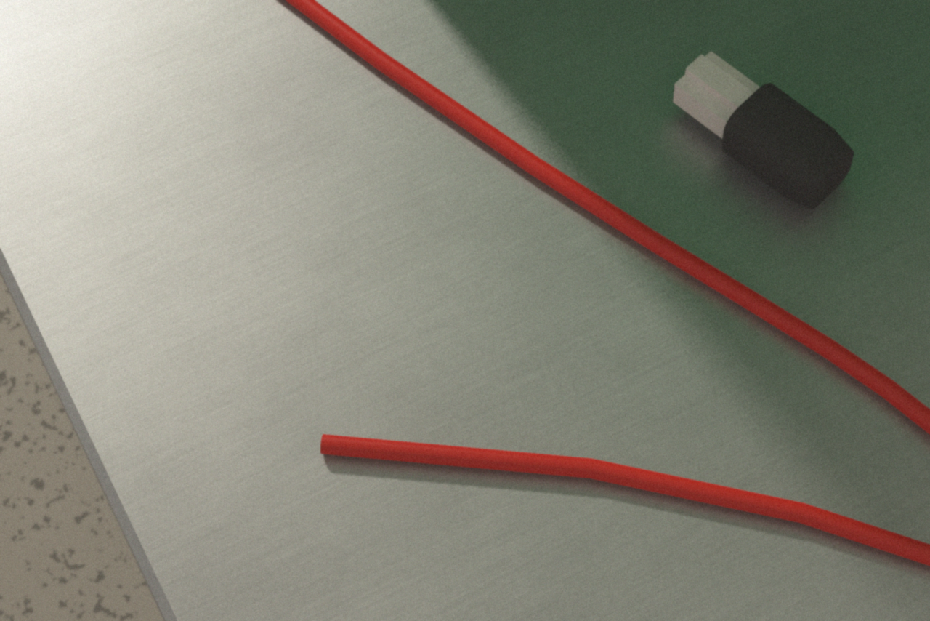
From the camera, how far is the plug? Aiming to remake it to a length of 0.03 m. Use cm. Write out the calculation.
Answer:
Actual span ≈ 4.0 cm
Edges: (686, 70), (838, 185)
Span in the image = √((838 - 686)² + (185 - 70)²) = 191 px
Focal length ≈ 2100 px
Depth = focal length · actual span / span in the image = 2100 · 4.0 / 191 = 44.0 cm
